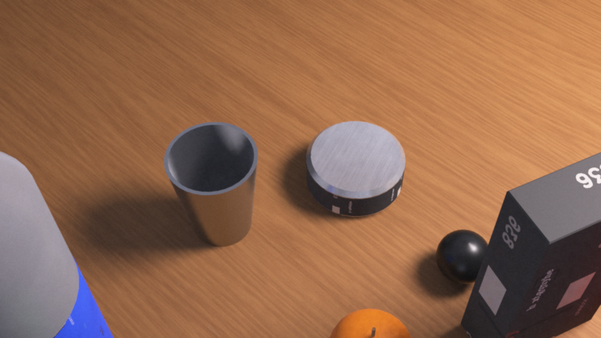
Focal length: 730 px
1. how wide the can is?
0.083 meters
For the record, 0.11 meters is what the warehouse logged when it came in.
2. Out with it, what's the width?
0.11 meters
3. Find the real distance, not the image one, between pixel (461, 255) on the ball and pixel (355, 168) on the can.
0.155 meters
